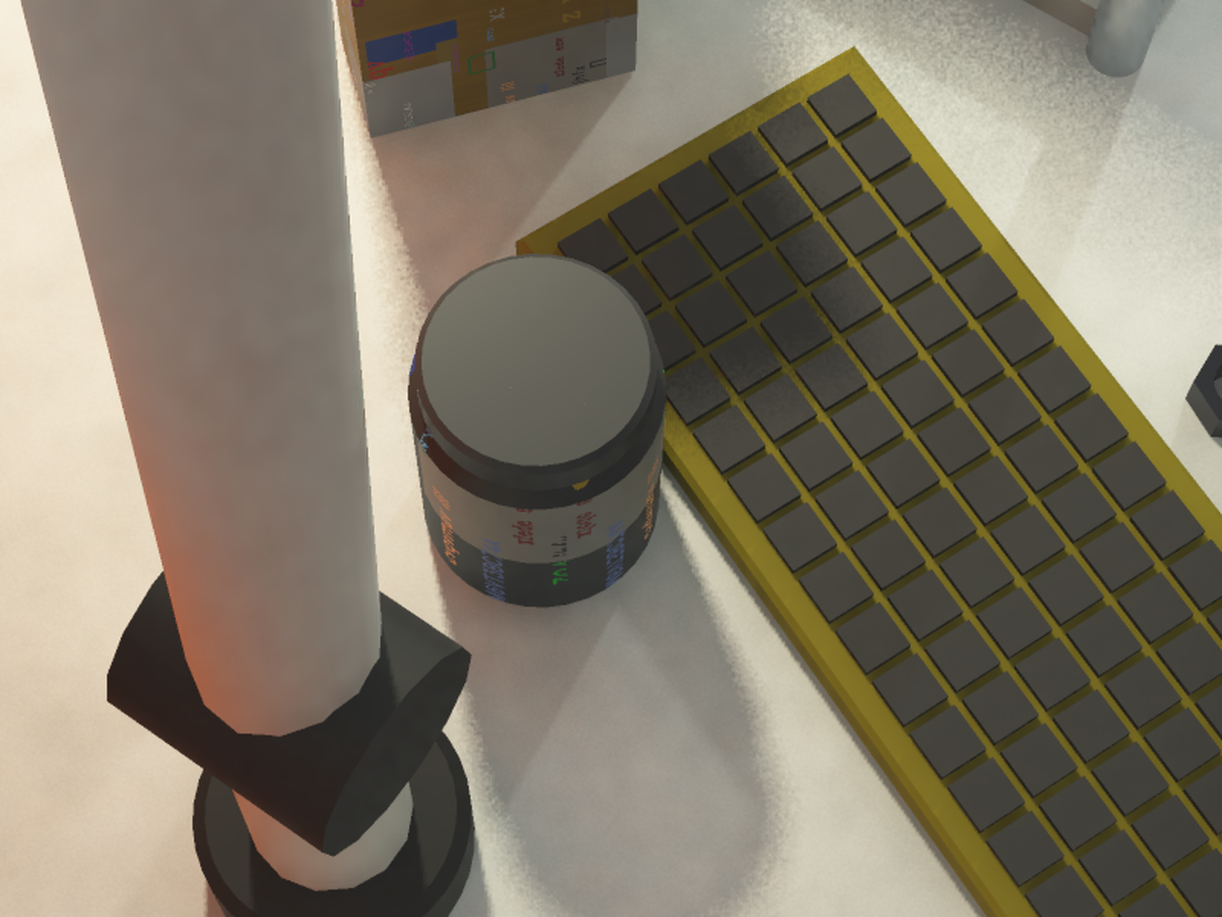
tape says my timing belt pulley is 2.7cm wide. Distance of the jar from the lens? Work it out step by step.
Physical size ≈ 6.9 cm
Opposite edges: (413, 430), (663, 430)
Size in the image = 663 - 413 = 250 px
Focal length ≈ 2880 px
Depth = focal length * physical size / size in the image = 2880 * 6.9 / 250 = 79.5 cm
